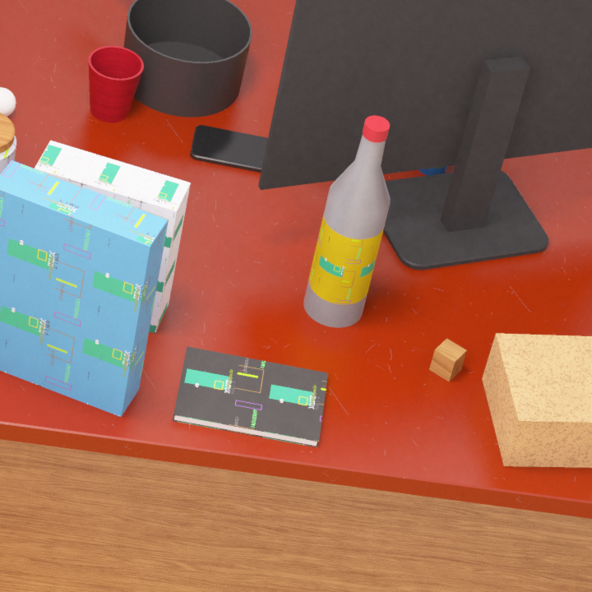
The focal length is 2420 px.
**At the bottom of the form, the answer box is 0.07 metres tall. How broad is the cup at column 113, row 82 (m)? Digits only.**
0.06

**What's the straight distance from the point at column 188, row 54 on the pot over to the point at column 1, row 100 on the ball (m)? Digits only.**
0.31

